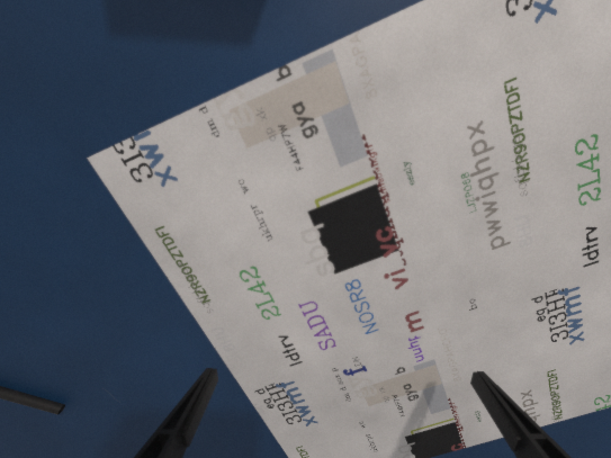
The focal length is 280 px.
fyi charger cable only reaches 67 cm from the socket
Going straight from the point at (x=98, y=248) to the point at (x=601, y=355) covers 23.6 cm.
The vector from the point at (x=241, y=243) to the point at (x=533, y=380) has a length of 16.1 cm.
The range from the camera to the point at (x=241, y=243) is 11.5 cm.
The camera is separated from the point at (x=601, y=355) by 12.6 cm.
